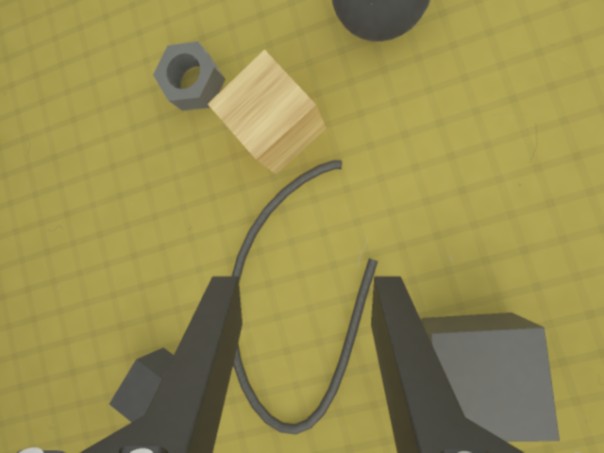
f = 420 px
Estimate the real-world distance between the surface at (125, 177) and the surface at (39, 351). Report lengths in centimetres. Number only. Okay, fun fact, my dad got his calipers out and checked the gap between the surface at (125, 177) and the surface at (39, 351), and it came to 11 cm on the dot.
11
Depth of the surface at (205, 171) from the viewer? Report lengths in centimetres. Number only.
22.6
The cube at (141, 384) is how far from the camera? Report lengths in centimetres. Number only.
19.8
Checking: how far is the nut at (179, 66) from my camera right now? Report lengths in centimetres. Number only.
22.5
